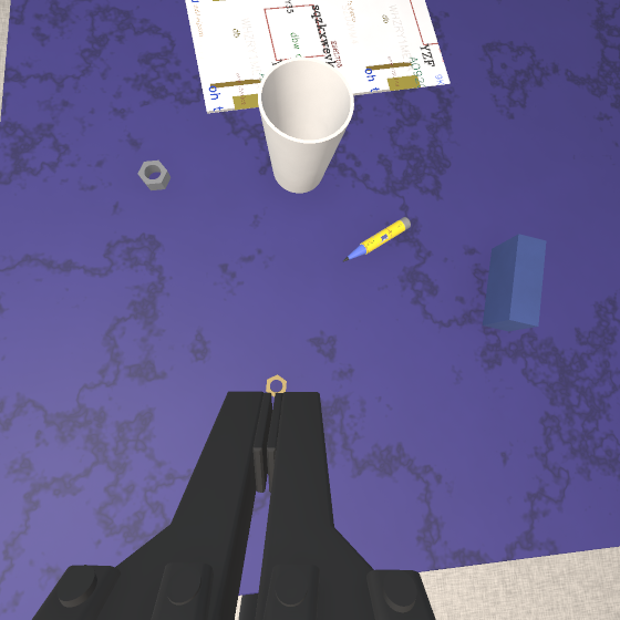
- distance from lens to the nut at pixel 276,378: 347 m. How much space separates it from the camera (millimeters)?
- 347 m can't be right. It looks like about 347 millimeters.
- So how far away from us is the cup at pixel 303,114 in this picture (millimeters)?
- 353 millimeters
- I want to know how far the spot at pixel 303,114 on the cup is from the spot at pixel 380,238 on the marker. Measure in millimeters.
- 146 millimeters
